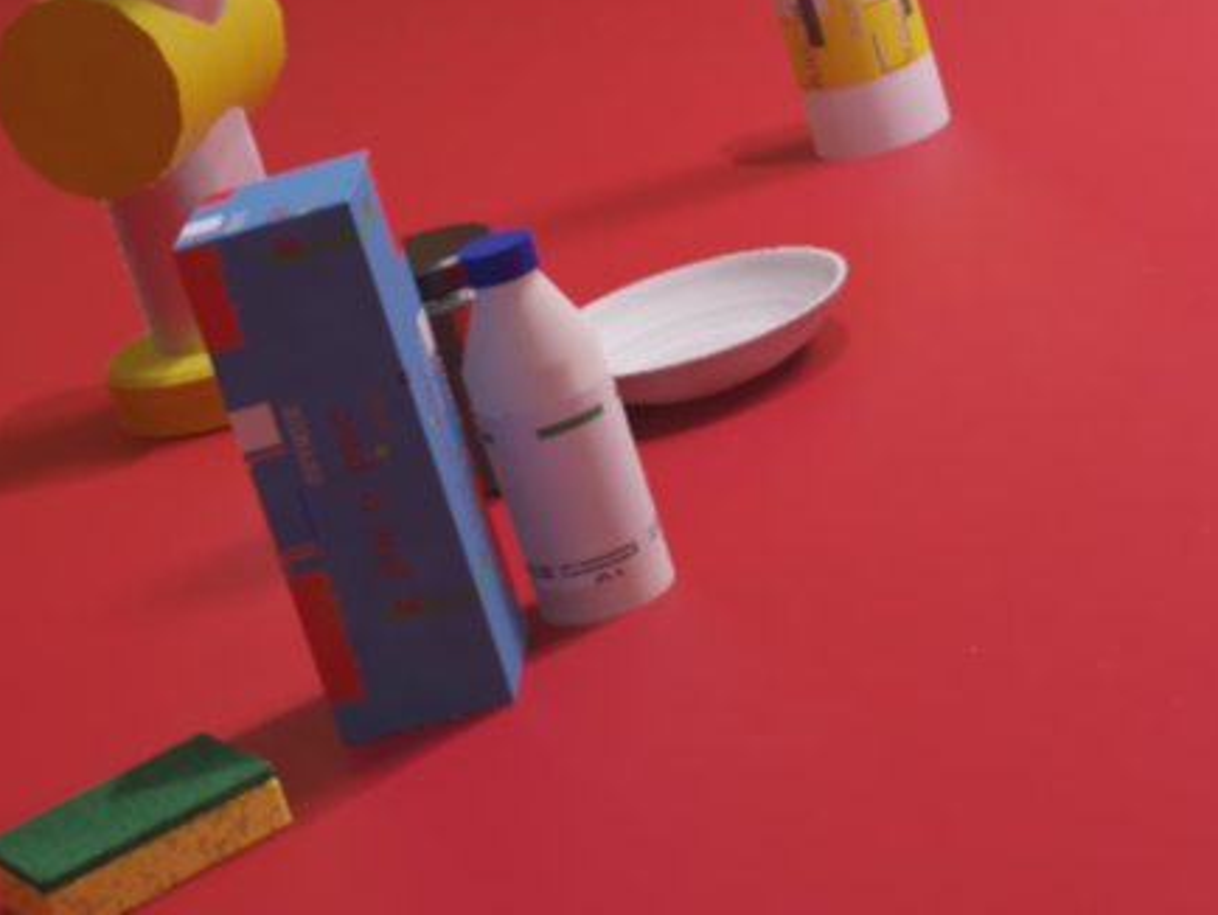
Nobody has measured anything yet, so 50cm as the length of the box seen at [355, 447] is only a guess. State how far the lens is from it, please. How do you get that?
Actual span ≈ 21.5 cm
Endpoints: (263, 179), (444, 720)
Apparent span = √((444 - 263)² + (720 - 179)²) = 570 px
Focal length ≈ 3600 px
Depth = focal length · actual span / apparent span = 3600 · 21.5 / 570 = 135.8 cm
